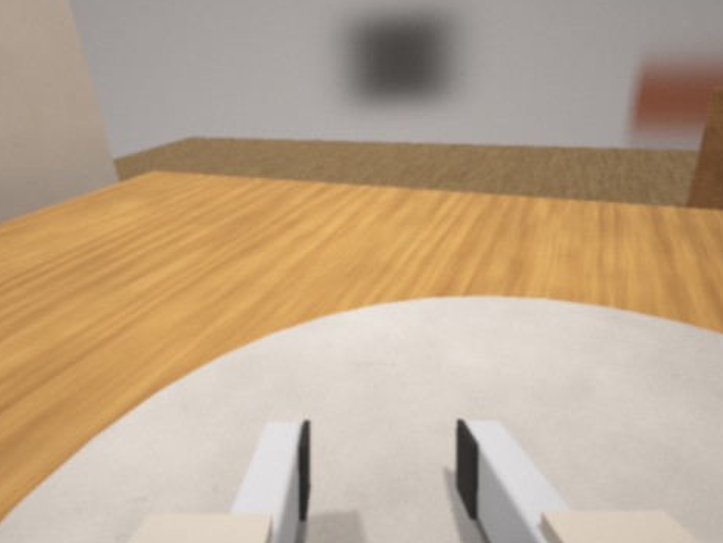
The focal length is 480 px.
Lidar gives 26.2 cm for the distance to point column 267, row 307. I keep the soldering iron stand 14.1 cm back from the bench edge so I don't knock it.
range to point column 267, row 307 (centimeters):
26.2
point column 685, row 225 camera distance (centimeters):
32.9
